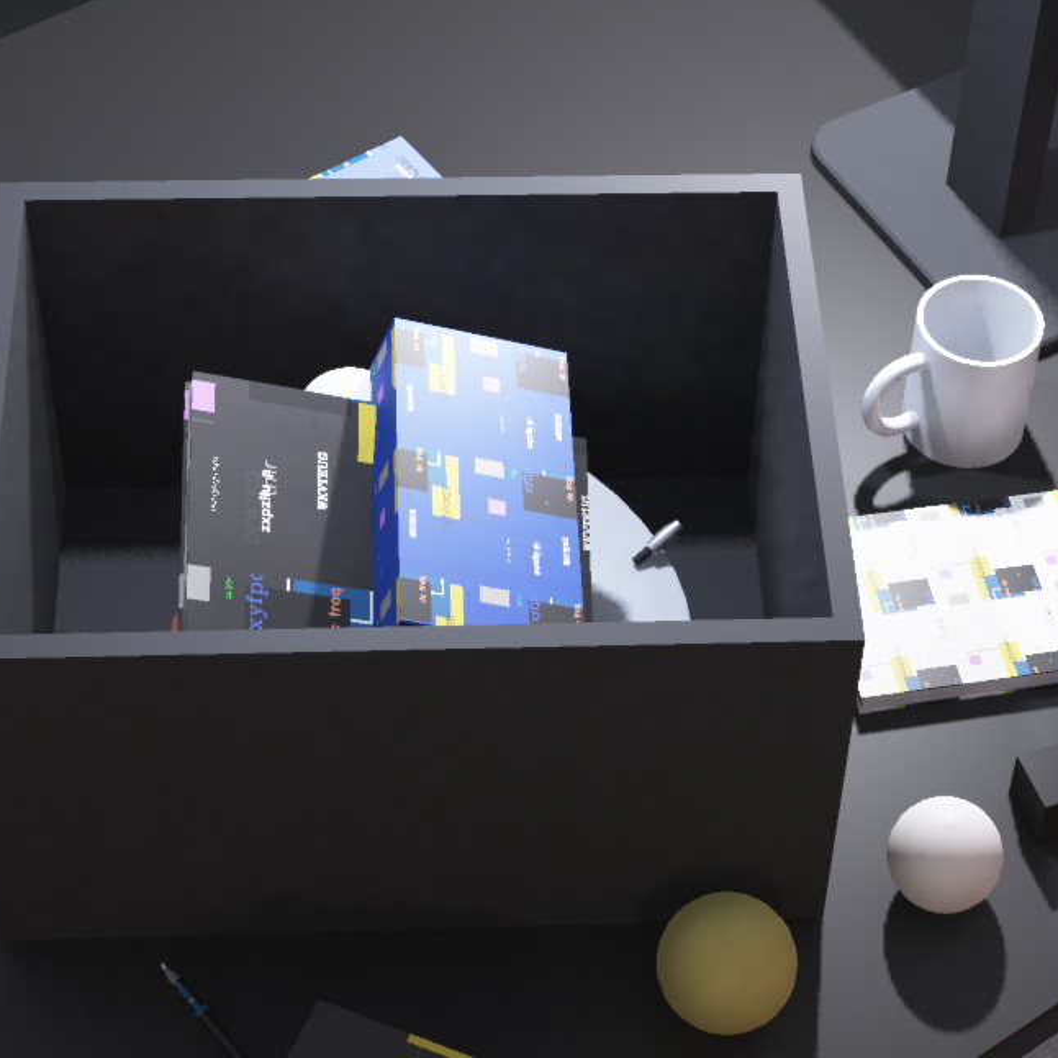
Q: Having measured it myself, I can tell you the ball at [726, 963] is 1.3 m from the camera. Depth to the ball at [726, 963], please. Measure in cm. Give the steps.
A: Distance ≈ 130.0 cm (your figure)
Answer: 130.0 cm
